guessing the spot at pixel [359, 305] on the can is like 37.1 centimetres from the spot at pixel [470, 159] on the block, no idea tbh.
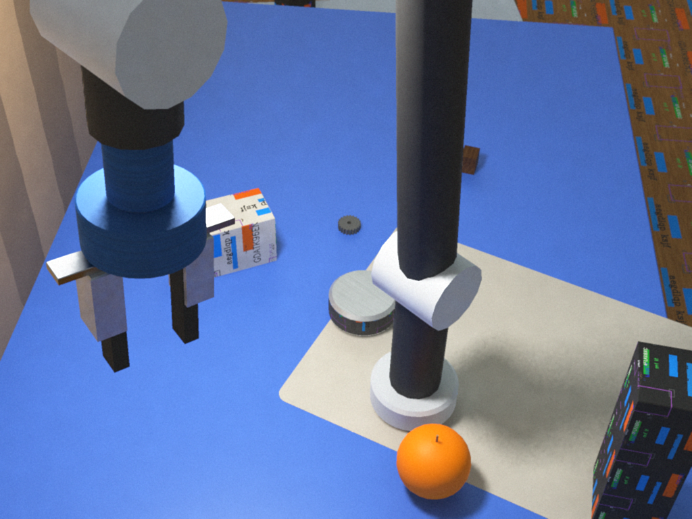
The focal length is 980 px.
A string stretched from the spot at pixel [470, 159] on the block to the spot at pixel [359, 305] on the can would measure 33.3 centimetres.
